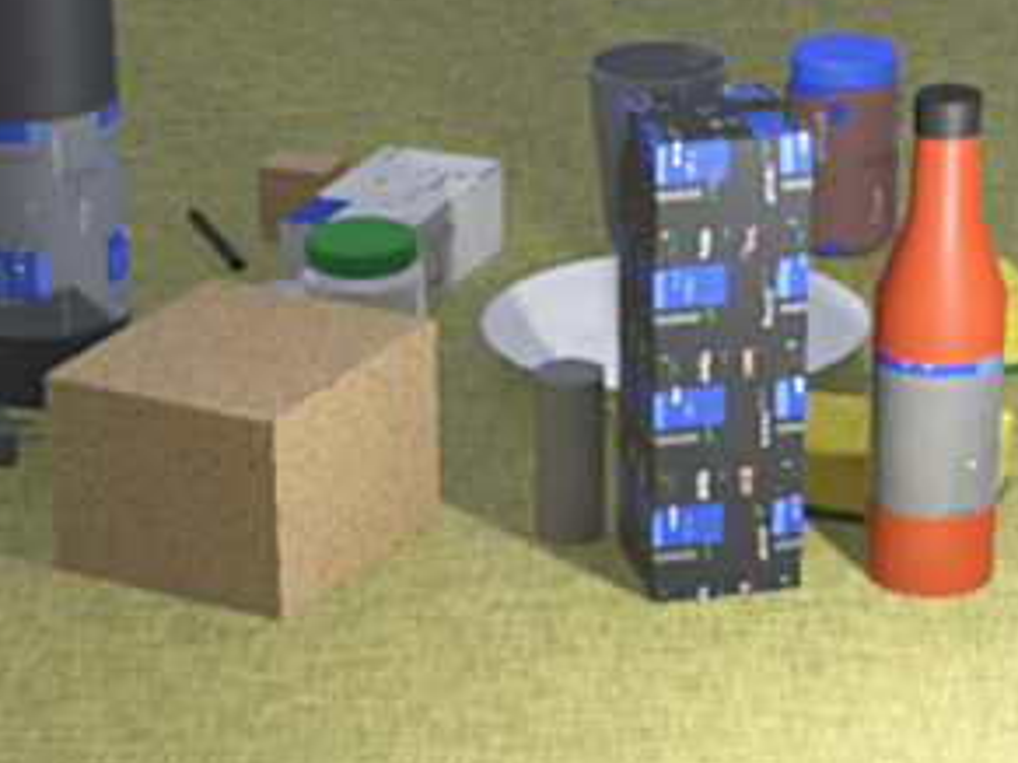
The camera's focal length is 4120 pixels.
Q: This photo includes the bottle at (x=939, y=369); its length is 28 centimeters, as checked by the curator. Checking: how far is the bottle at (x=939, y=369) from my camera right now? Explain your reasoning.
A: Real size ≈ 28.0 cm (from the question)
Endpoints: (929, 597), (947, 86)
Apparent size = √((947 − 929)² + (597 − 86)²) = 511 px
Depth = focal length × real size / apparent size = 4120 × 28.0 / 511 = 225.8 cm
